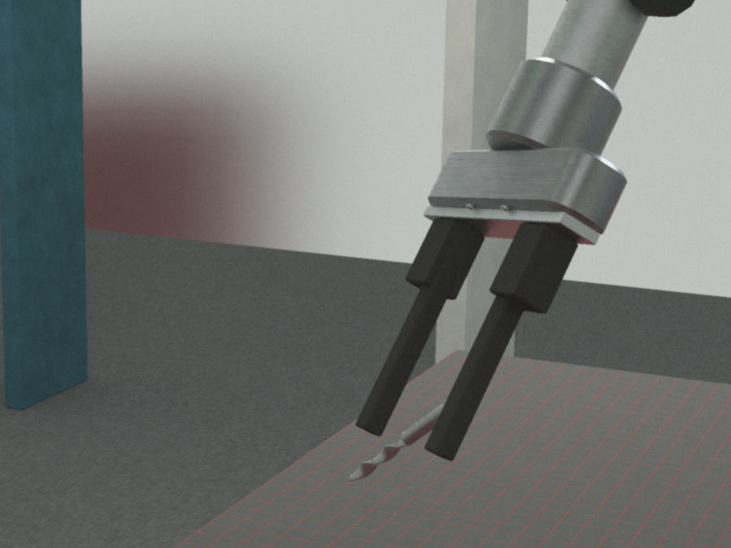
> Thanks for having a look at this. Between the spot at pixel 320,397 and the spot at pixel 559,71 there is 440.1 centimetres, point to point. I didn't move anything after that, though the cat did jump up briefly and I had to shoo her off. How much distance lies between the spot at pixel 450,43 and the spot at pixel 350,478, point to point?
216.1 centimetres
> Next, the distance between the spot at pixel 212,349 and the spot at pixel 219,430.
96 centimetres
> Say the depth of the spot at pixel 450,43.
307.1 centimetres
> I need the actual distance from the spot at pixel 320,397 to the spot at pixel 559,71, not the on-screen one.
440.1 centimetres
